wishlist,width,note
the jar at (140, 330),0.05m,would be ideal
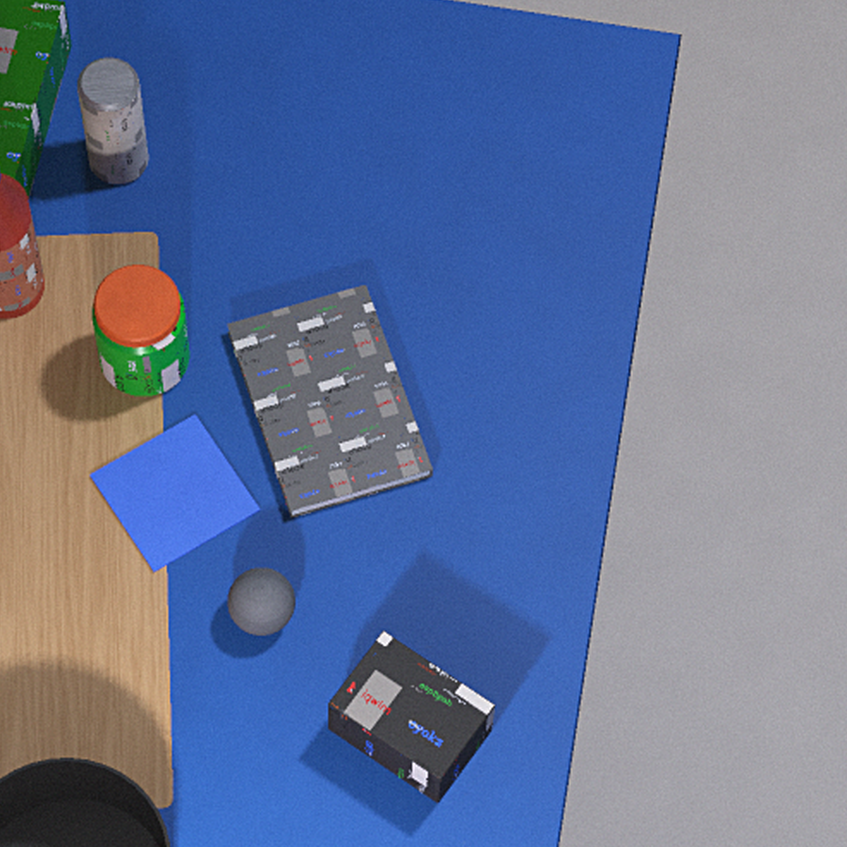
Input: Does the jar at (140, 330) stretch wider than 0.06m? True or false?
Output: True
